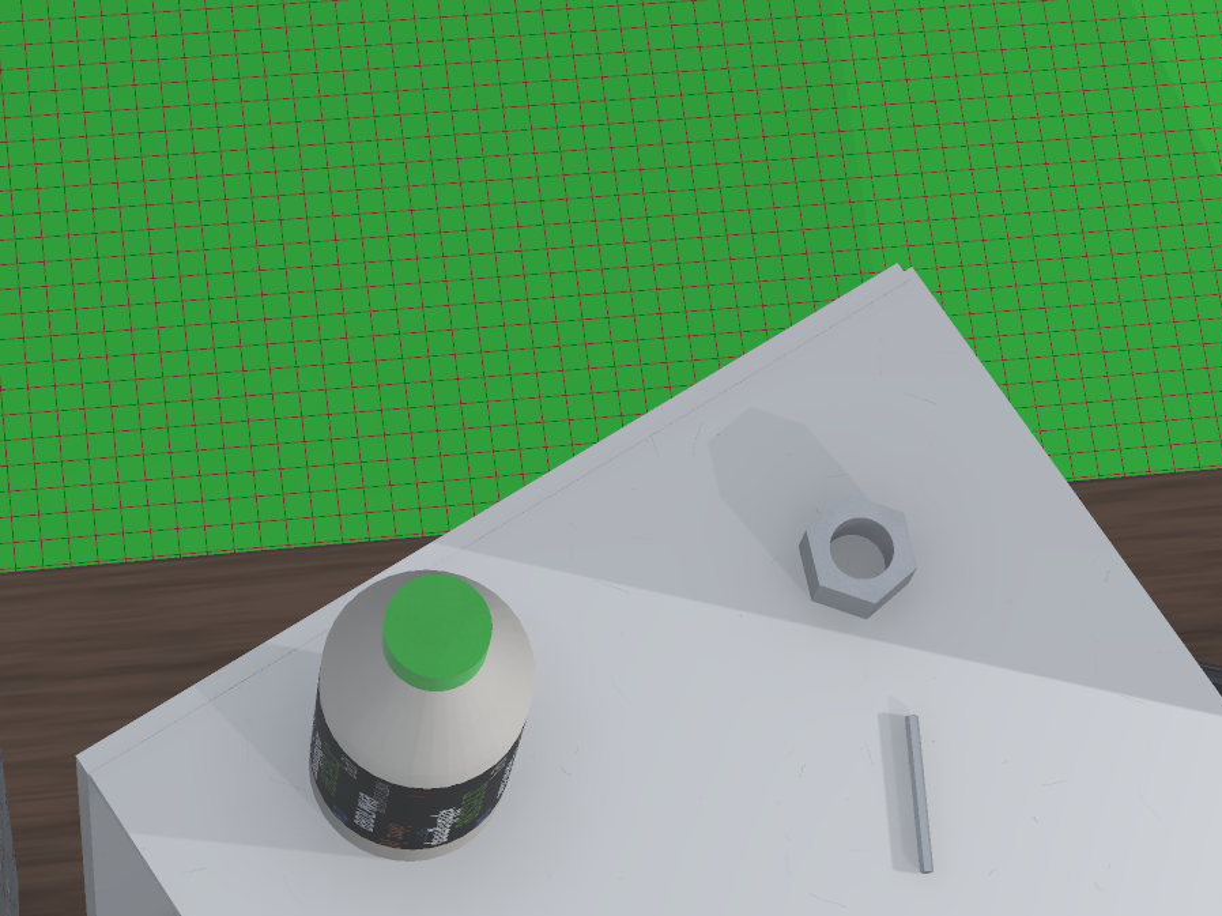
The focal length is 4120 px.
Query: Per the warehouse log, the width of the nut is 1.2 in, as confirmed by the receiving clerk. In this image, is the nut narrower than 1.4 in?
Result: Yes.
